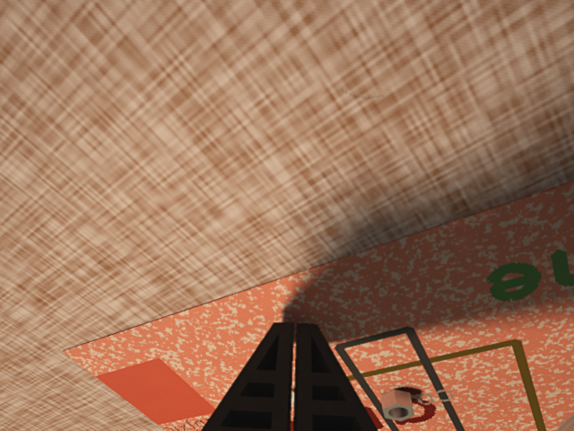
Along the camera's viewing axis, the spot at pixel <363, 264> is 9cm out.
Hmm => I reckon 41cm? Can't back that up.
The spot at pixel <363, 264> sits 9cm from the camera.
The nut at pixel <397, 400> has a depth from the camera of 12cm.
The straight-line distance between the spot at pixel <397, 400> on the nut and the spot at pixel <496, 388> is 3cm.
